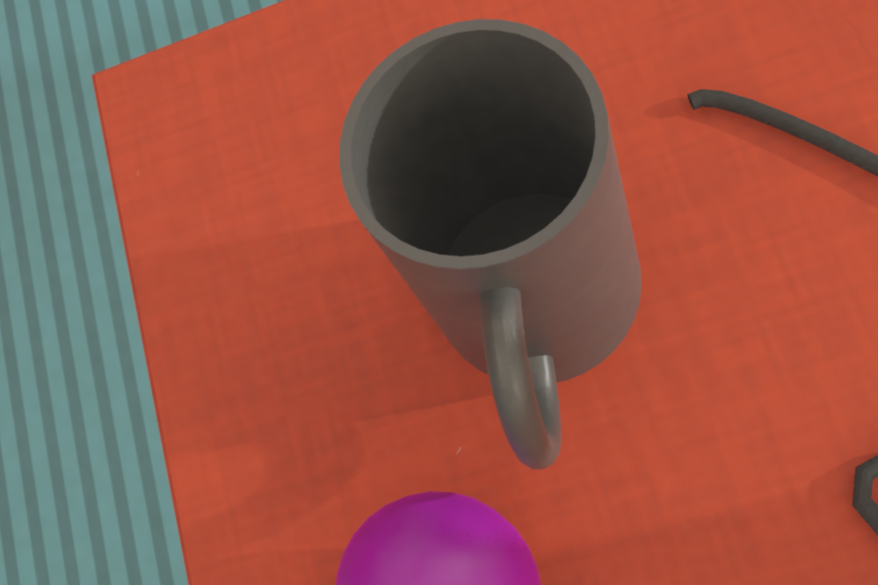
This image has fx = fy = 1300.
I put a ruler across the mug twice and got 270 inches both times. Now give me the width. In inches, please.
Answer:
I think there's been a mix-up: it looks like 2.5 inches, not 270 inches.
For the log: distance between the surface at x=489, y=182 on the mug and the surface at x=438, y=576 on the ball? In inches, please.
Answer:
5.1 inches
